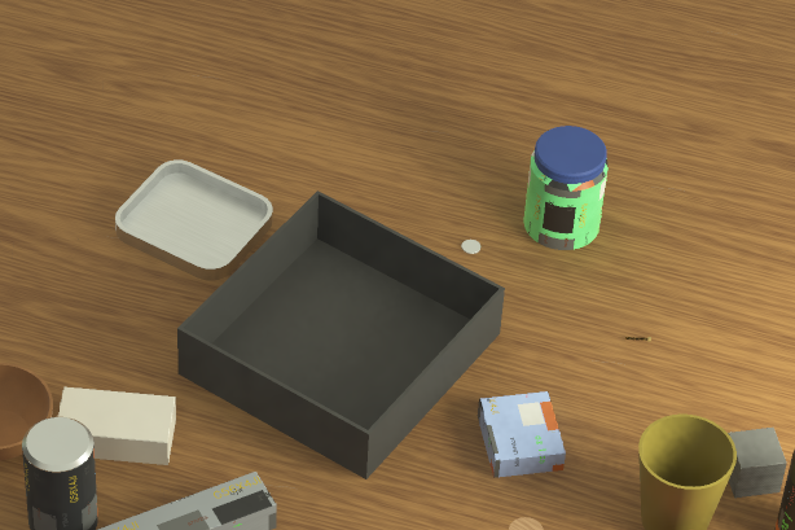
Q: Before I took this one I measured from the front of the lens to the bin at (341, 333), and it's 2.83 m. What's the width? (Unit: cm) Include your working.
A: Distance from the camera ~ 283.0 cm, as given
Edge pixels: (236, 272), (447, 390)
Size in the image = sqrt((447 - 236)**2 + (390 - 272)**2) = 242 px
Focal length ~ 2850 px
True size = distance from the camera * size in the image / focal length = 283.0 * 242 / 2850 = 24.0 cm
